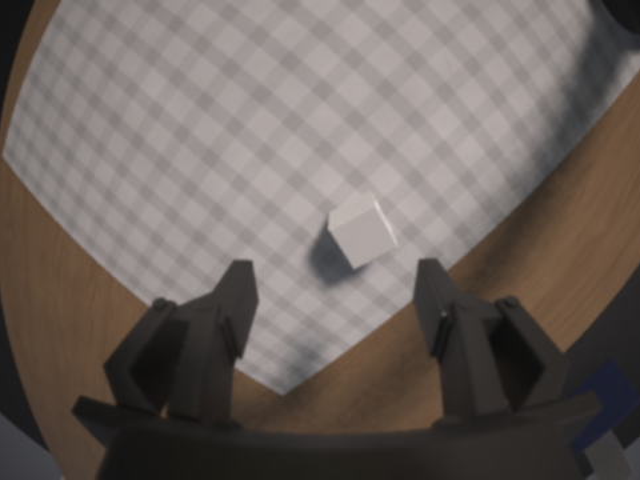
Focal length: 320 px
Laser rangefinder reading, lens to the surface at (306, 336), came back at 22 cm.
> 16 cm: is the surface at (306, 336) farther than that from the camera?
yes
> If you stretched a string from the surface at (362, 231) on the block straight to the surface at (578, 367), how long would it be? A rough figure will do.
~166 cm
